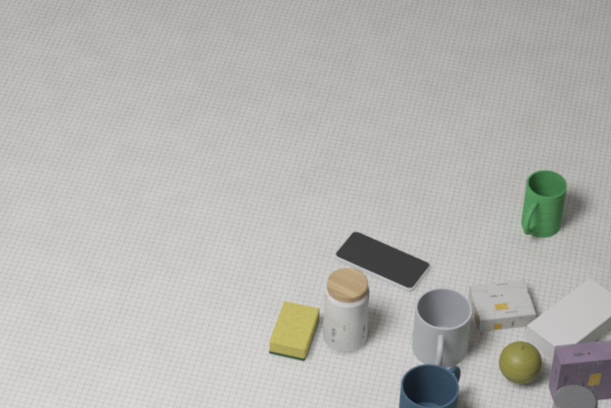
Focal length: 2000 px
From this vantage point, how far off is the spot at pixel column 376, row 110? The distance from the camera to the spot at pixel column 376, row 110 is 3.59 m.
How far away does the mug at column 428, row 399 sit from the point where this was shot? The z-distance from the camera to the mug at column 428, row 399 is 3.09 m.
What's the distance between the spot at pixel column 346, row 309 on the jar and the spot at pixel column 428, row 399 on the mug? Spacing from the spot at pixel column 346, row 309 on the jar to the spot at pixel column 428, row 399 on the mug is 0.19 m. The direct distance between the spot at pixel column 346, row 309 on the jar and the spot at pixel column 428, row 399 on the mug works out to 0.19 m.
